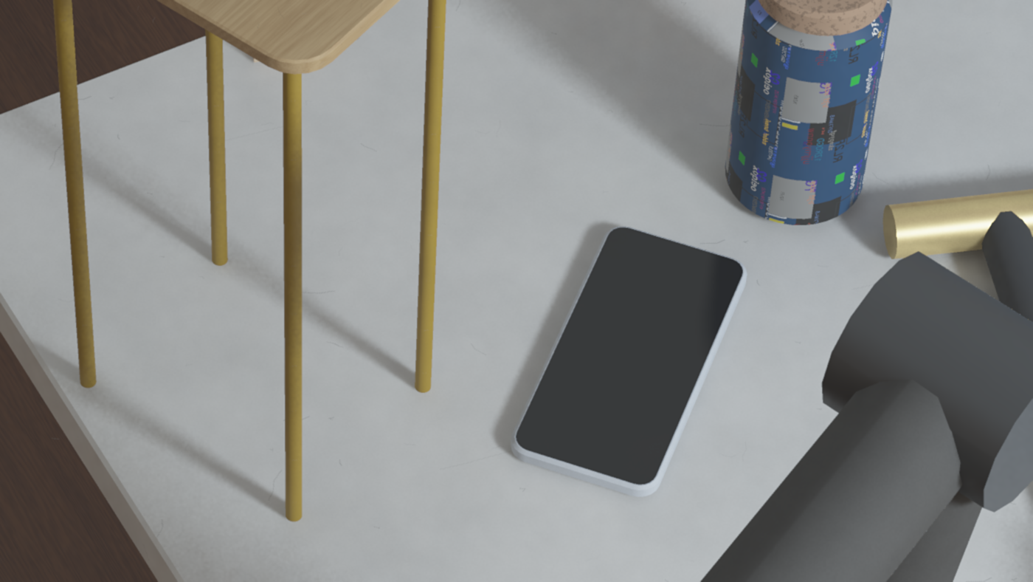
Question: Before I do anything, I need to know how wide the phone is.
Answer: ~0.07 m.

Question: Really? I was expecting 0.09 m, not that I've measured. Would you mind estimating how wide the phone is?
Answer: ~0.07 m.

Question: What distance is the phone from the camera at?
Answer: ~1.86 m.

